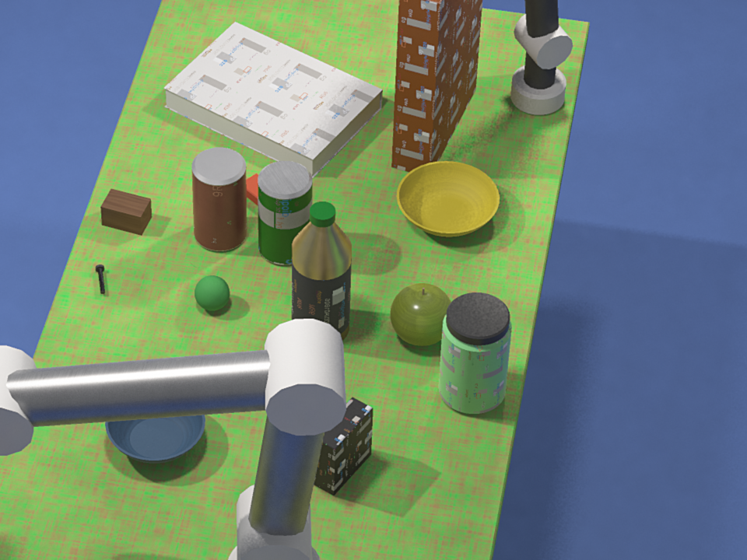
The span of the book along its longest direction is 0.24 m.
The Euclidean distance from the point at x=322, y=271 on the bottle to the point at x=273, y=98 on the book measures 0.42 m.
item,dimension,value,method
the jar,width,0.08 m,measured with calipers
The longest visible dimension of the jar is 0.15 m.
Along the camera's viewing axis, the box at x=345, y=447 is 3 m out.
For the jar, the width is 0.08 m.
